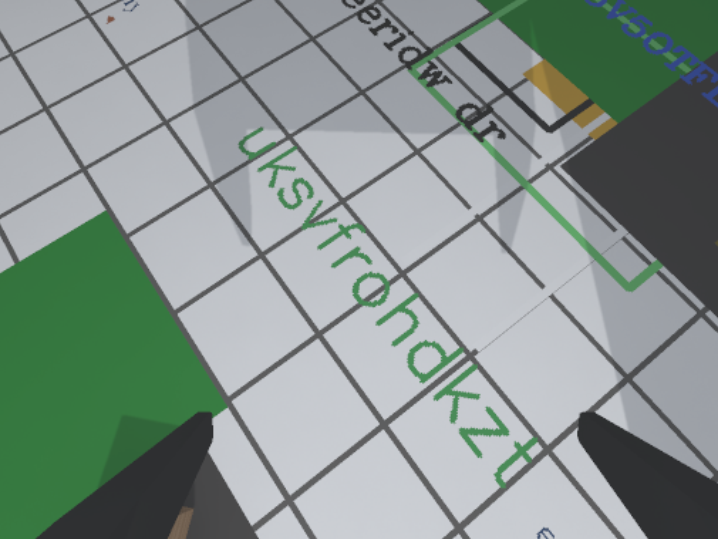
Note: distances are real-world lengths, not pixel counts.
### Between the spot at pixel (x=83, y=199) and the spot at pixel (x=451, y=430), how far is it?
6.7 inches

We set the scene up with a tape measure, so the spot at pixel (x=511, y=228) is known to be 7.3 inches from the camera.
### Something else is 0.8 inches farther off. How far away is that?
8.1 inches

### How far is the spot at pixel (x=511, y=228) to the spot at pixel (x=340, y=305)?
3 inches

